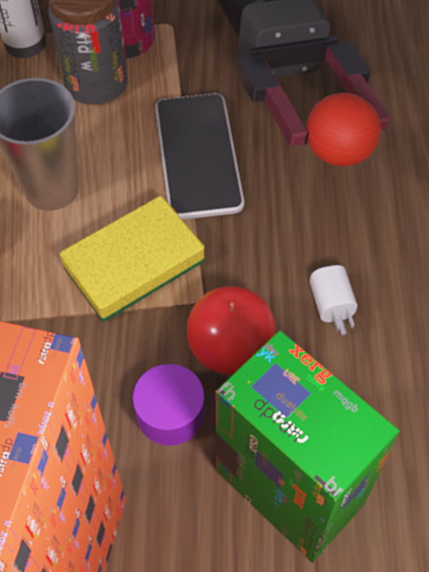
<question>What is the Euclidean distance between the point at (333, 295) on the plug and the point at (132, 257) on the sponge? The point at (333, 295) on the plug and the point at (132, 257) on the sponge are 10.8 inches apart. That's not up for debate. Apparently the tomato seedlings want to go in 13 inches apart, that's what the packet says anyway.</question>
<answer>10.8 inches</answer>
